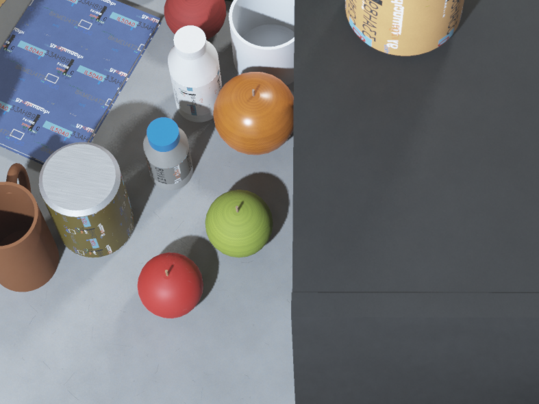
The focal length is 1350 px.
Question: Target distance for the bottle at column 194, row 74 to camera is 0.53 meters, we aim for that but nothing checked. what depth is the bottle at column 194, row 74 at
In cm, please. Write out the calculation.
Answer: Physical size ≈ 4.7 cm
Edge pixels: (170, 78), (219, 69)
Apparent size = sqrt((219 - 170)^2 + (78 - 69)^2) = 50 px
Depth = focal length * physical size / apparent size = 1350 * 4.7 / 50 = 126.9 cm
